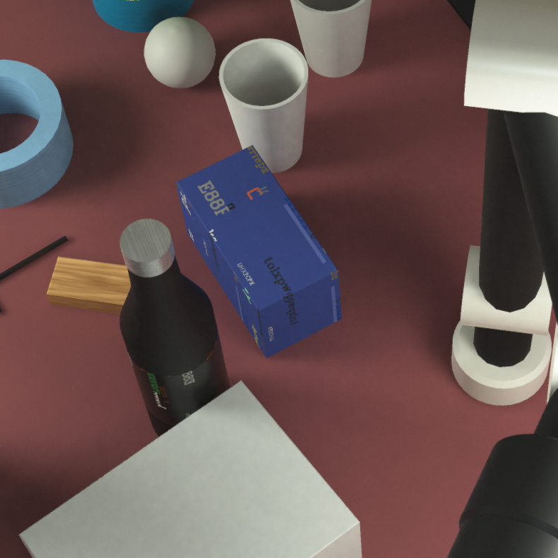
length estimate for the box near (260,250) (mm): 143
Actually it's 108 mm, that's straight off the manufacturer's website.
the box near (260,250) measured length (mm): 108
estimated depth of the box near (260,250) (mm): 807
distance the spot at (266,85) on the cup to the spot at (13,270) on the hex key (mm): 181
